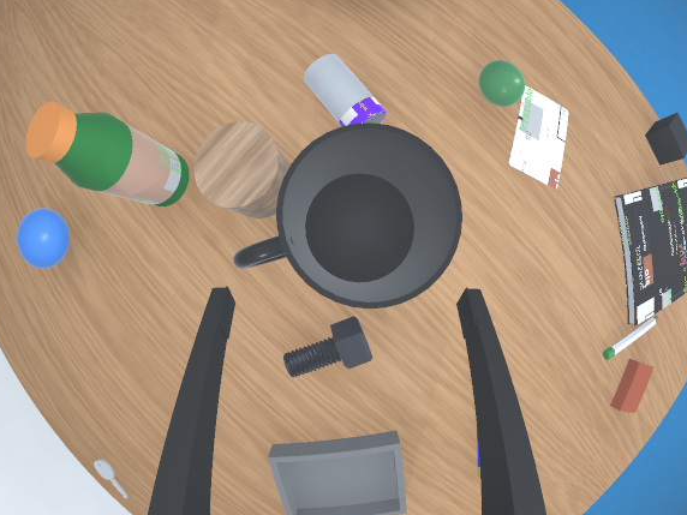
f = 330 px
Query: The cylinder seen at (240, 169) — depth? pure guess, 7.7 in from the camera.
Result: 7 in
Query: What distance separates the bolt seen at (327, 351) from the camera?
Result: 8.7 in
